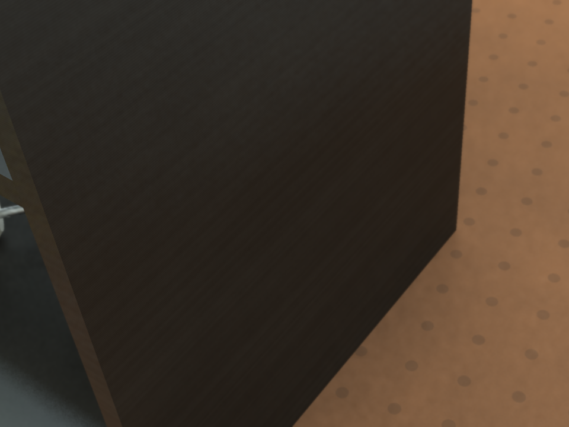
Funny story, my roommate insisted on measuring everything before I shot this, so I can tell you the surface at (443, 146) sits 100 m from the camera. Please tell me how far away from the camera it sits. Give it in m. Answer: 100 m can't be right. It looks like about 0.347 m.
